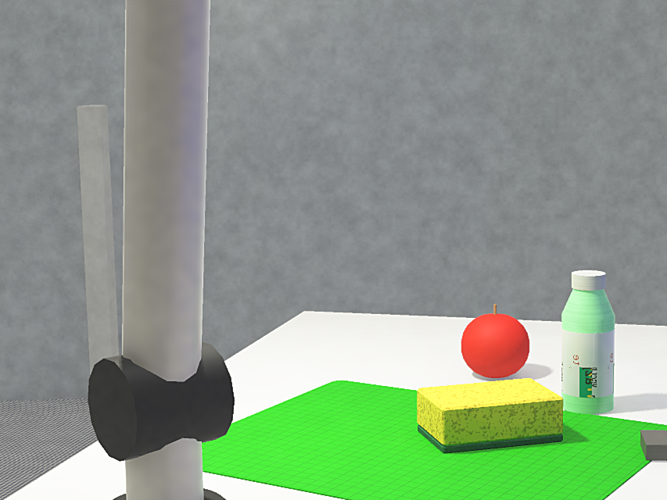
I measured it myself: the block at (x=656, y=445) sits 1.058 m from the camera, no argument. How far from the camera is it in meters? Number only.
1.058
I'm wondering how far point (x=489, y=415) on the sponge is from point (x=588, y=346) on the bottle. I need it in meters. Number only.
0.144
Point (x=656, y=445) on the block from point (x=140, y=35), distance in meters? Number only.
0.538
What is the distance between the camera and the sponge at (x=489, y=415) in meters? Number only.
1.094
